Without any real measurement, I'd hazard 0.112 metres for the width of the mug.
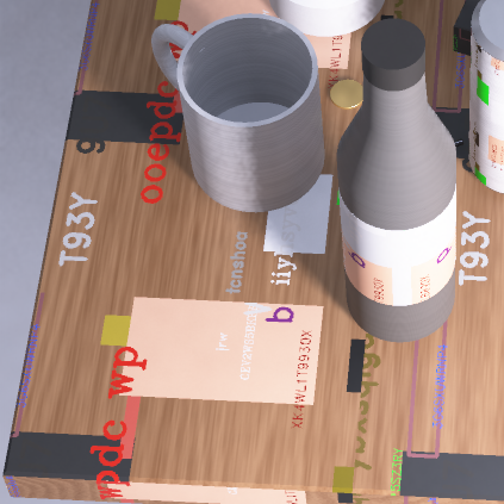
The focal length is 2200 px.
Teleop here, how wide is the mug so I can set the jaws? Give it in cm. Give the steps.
Distance ≈ 119.7 cm
Edges: (185, 121), (319, 104)
Apparent size = √((319 - 185)² + (121 - 104)²) = 135 px
Actual size = distance × apparent size / focal length = 119.7 × 135 / 2200 = 7.3 cm
